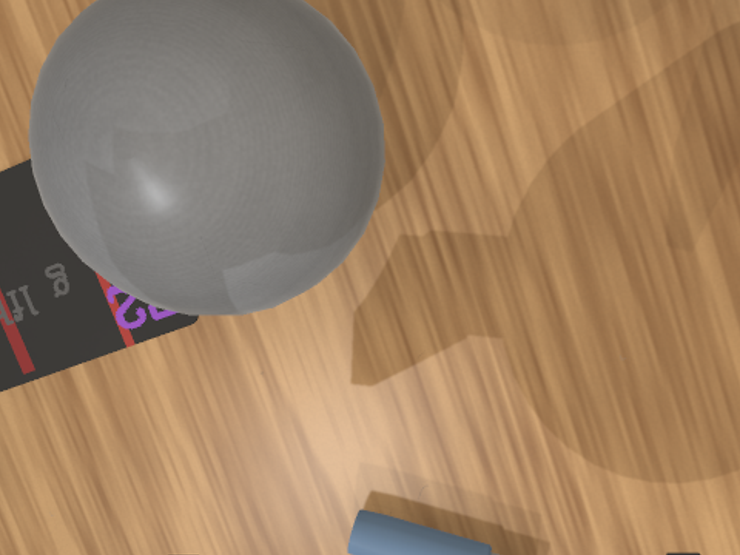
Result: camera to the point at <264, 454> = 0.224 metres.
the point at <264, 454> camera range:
0.224 metres.
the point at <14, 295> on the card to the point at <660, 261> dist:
0.189 metres.
